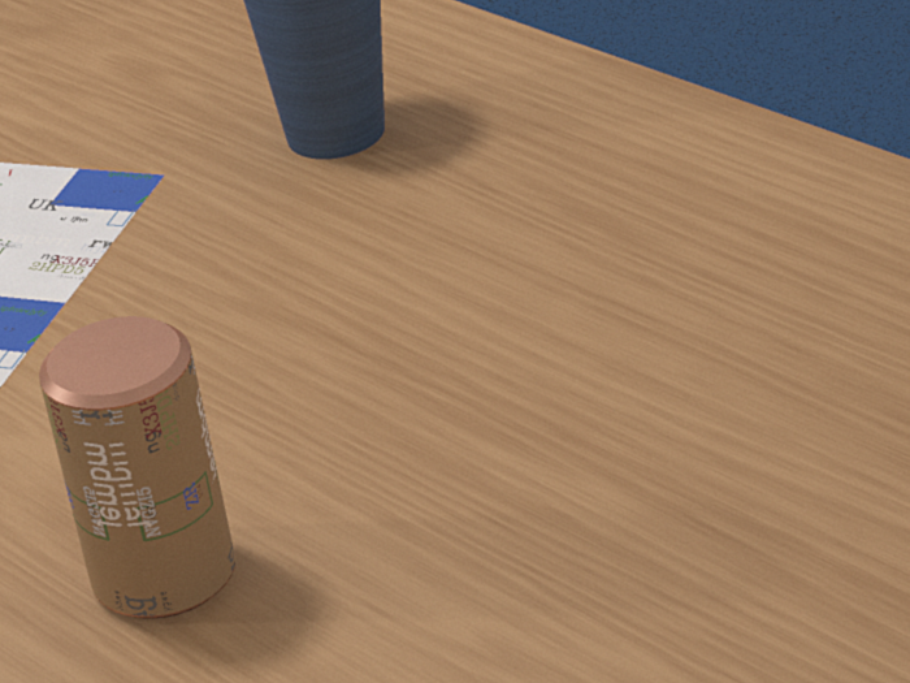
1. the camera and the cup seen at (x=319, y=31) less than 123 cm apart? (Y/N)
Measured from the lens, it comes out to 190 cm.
N
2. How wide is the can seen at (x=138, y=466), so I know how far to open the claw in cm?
8.3
